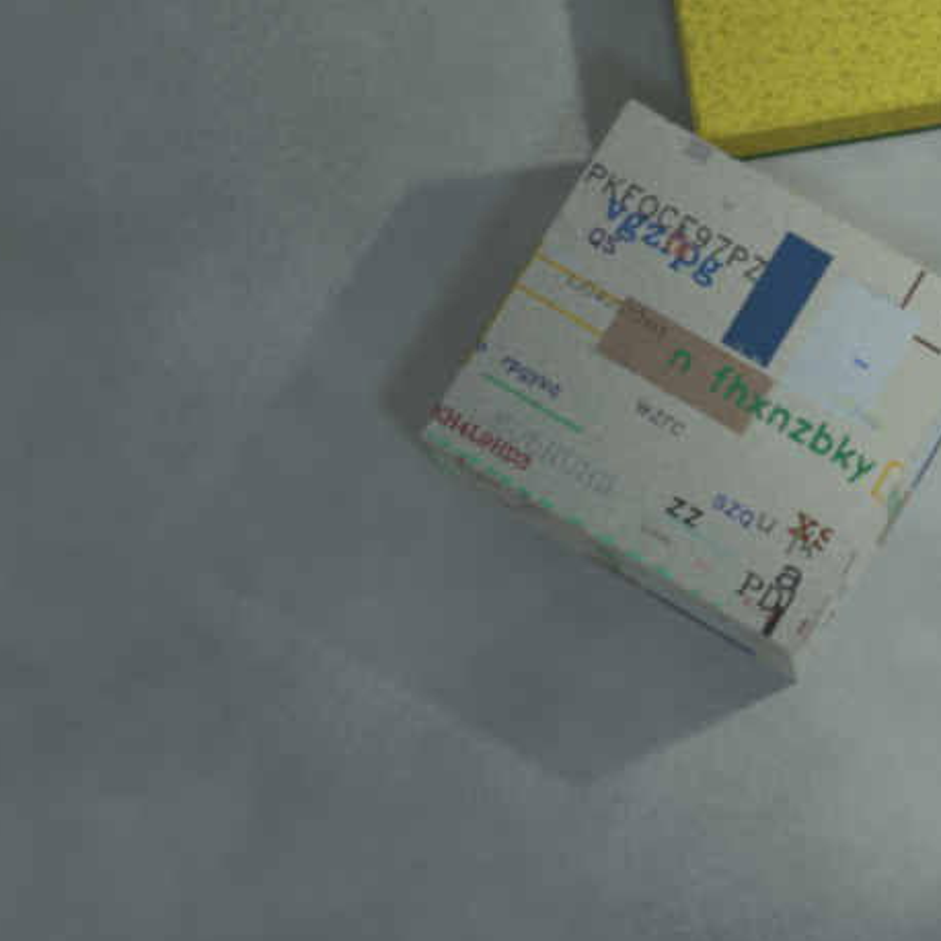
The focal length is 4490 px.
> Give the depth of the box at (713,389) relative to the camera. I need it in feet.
4.6
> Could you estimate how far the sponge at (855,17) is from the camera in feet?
4.8
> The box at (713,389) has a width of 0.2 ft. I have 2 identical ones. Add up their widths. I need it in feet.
0.4
